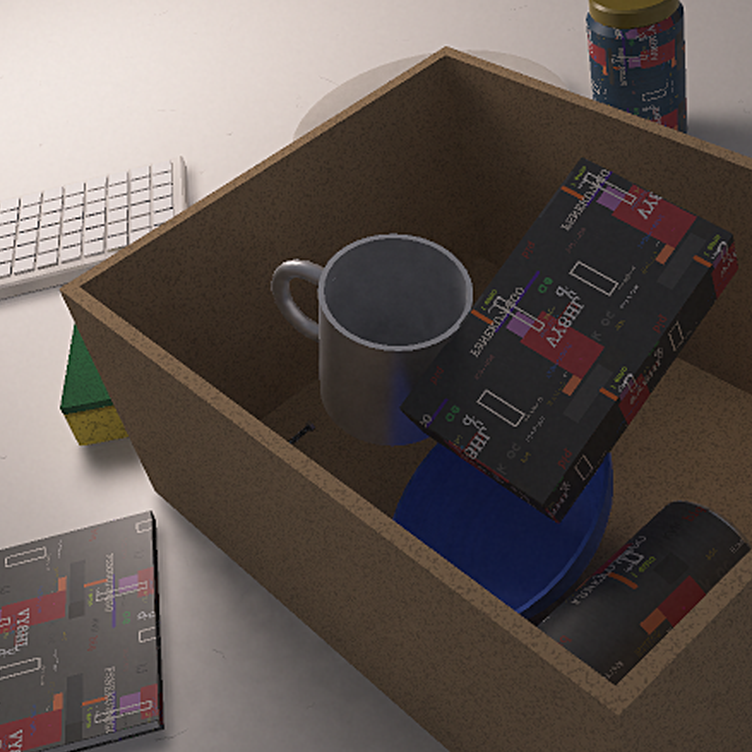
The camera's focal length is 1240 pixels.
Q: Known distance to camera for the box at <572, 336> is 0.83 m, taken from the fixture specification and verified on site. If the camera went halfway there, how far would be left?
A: 0.415 m
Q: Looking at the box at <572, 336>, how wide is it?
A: around 0.133 m
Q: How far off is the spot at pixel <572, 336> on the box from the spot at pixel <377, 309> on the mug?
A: around 0.195 m
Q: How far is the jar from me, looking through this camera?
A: around 1.202 m
